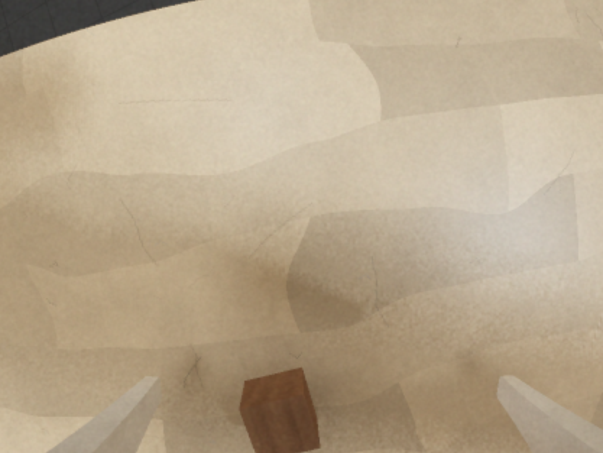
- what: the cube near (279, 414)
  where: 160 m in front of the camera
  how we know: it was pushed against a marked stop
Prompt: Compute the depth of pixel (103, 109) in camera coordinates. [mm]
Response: 175 millimeters.

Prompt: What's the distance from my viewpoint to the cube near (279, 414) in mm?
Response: That 160 m doesn't fit this picture. I'd estimate 165 millimeters.

